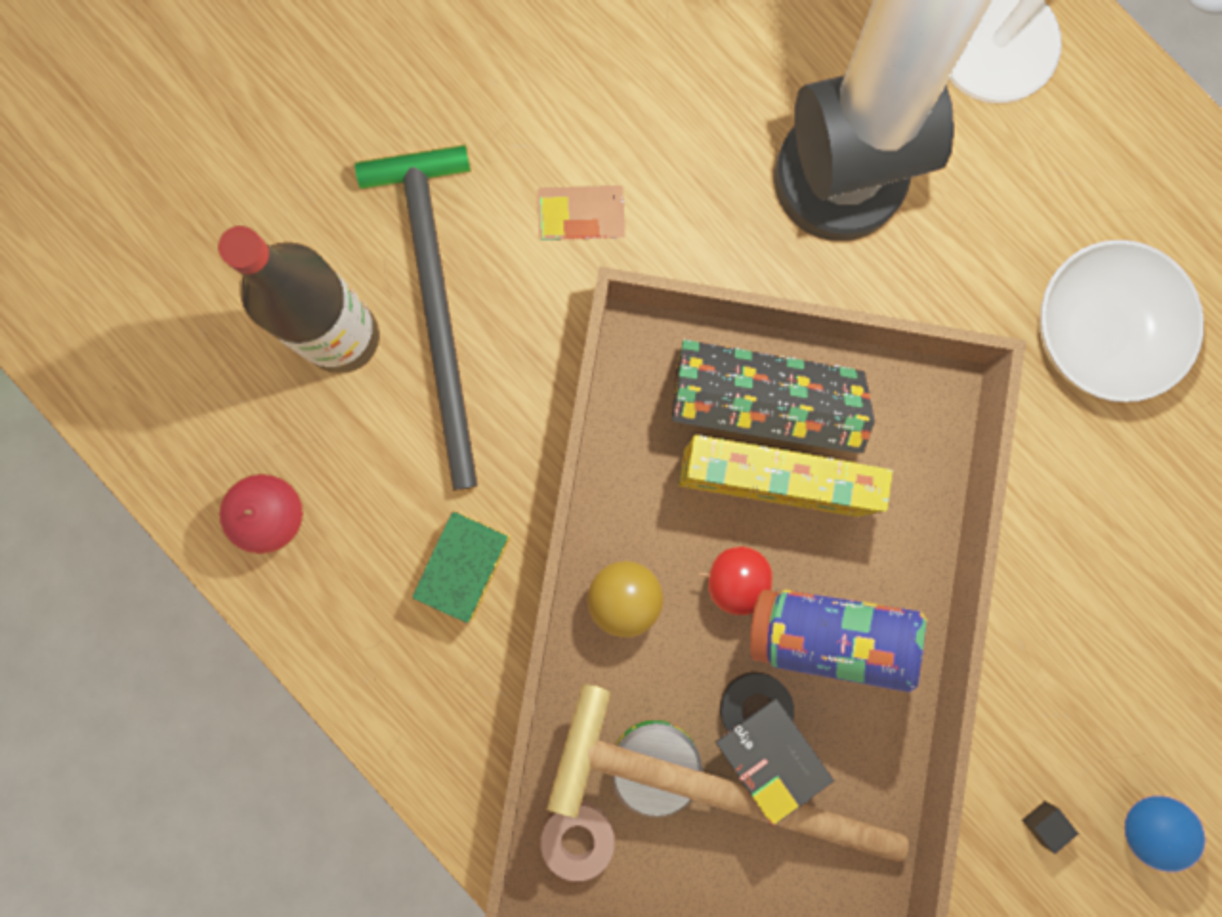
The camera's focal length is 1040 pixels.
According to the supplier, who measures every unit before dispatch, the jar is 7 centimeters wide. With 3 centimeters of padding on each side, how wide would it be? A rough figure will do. 13 centimeters.
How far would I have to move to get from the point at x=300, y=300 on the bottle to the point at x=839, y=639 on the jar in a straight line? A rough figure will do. 55 centimeters.
